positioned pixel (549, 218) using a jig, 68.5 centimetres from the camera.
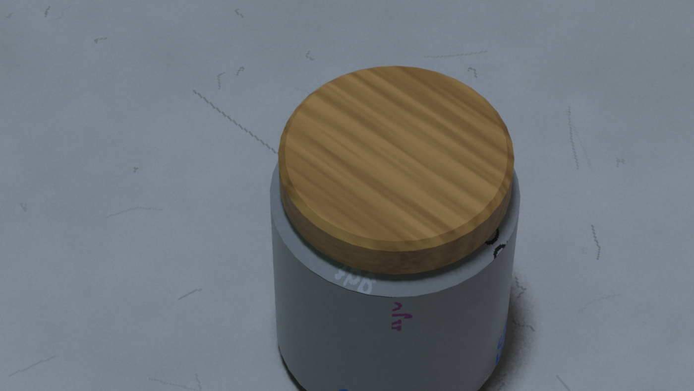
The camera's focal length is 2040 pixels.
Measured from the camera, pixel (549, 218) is 68.5 centimetres away.
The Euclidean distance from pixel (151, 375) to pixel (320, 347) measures 6.7 centimetres.
